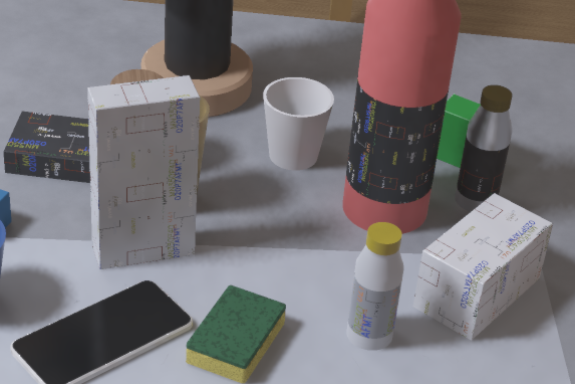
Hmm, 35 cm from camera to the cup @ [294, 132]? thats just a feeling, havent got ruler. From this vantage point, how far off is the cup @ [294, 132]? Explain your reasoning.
Actual size ≈ 9.6 cm
Endpoints: (279, 166), (303, 79)
Size in pixels = √((303 - 279)² + (166 - 79)²) = 90 px
Focal length ≈ 1360 px
Distance from the camera = focal length · actual size / size in pixels = 1360 · 9.6 / 90 = 145.1 cm
